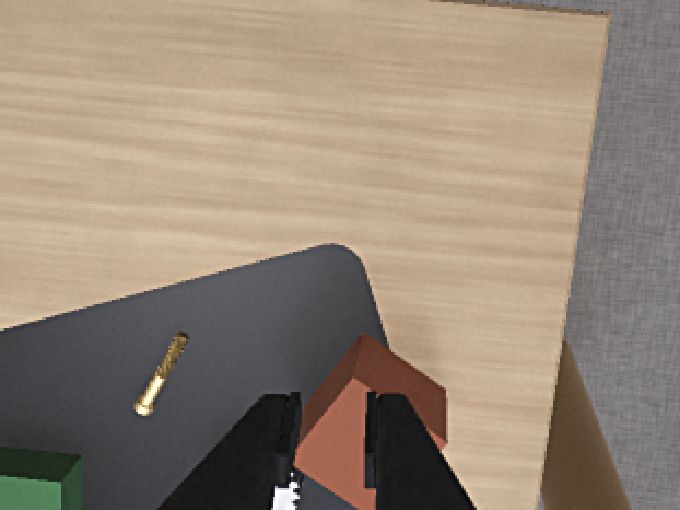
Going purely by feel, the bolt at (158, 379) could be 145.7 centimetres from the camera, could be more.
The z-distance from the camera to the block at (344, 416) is 34.4 centimetres.
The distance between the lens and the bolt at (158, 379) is 39.2 centimetres.
